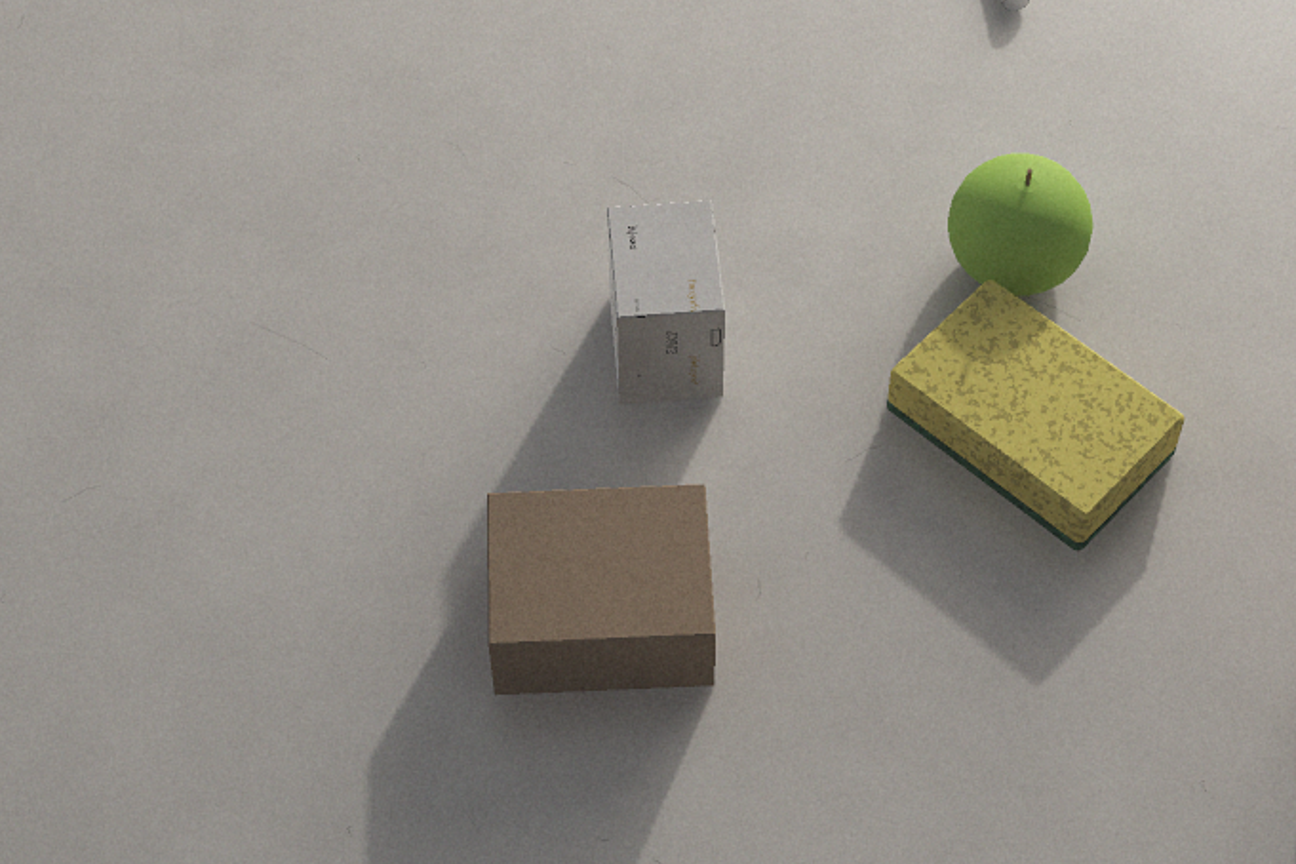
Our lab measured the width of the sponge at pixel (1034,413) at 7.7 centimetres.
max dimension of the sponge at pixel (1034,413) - 11.5 centimetres
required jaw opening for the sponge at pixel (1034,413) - 7.7 centimetres
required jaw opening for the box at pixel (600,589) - 9.4 centimetres
